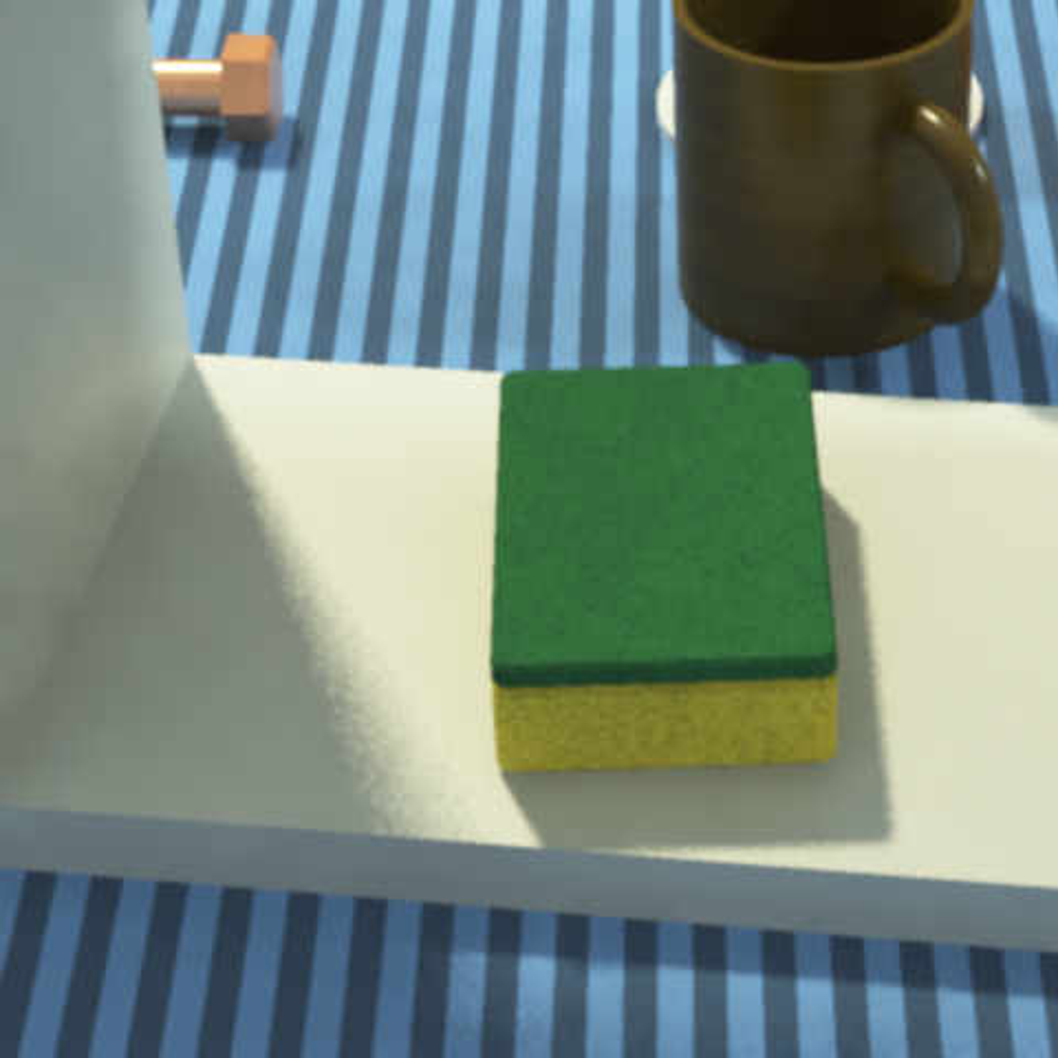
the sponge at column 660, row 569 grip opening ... 6.7 cm
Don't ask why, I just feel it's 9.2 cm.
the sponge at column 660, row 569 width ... 6.7 cm
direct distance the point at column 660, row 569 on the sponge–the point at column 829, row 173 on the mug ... 15 cm
